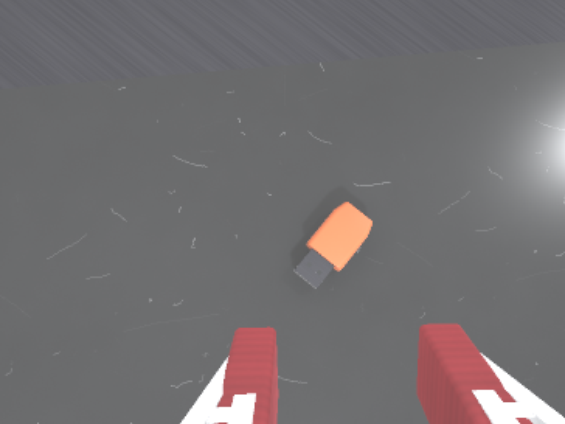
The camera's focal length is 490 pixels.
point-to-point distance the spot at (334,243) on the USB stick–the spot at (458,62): 0.11 m
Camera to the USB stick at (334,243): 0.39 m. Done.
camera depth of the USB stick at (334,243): 0.39 m
